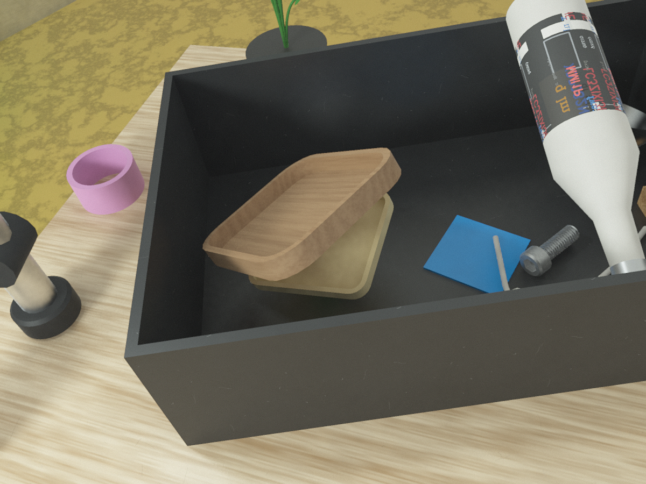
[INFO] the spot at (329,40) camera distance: 88.6 inches.
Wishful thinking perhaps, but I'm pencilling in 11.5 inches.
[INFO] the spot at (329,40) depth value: 88.6 inches.
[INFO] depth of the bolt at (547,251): 26.5 inches.
